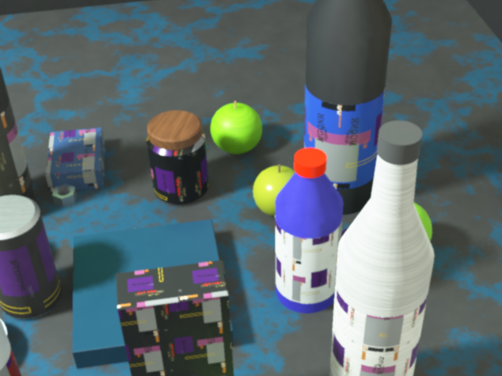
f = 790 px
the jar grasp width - 7 centimetres
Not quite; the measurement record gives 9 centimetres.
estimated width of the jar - 9 centimetres
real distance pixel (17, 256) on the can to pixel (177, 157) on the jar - 31 centimetres
